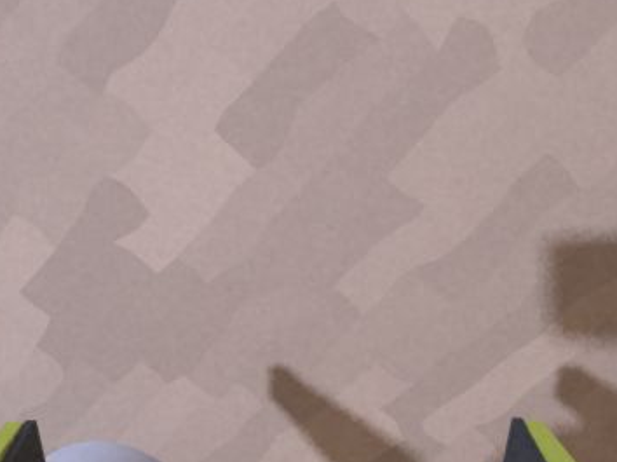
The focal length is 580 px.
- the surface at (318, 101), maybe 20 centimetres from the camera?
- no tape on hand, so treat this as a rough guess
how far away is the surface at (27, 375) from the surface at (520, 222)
18.4 centimetres.
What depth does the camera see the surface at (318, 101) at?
17.6 centimetres.
